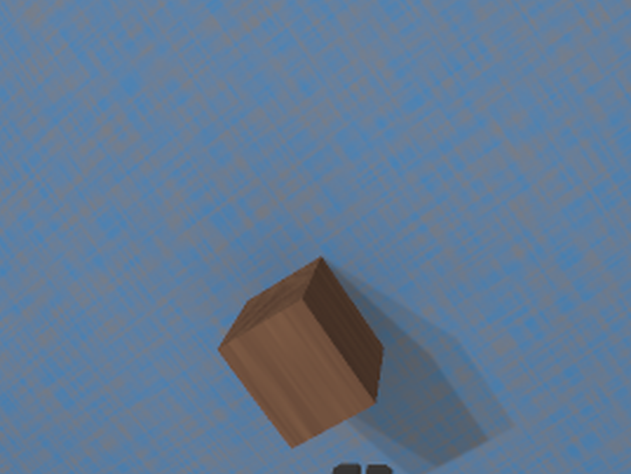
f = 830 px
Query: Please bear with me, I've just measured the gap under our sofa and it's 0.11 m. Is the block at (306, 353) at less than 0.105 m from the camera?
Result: no
